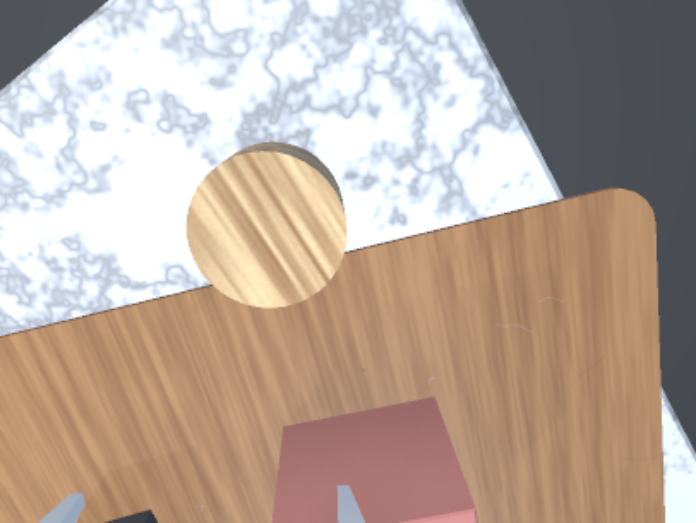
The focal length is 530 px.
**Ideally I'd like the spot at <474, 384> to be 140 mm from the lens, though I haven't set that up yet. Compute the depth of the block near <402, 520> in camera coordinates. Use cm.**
The block near <402, 520> has a depth from the camera of 13.4 cm.

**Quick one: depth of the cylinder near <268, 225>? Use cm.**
The cylinder near <268, 225> sits 13.7 cm from the camera.

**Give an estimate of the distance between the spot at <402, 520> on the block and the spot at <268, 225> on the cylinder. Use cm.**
The direct distance between the spot at <402, 520> on the block and the spot at <268, 225> on the cylinder works out to 8.3 cm.

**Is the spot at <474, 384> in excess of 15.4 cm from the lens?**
Yes.

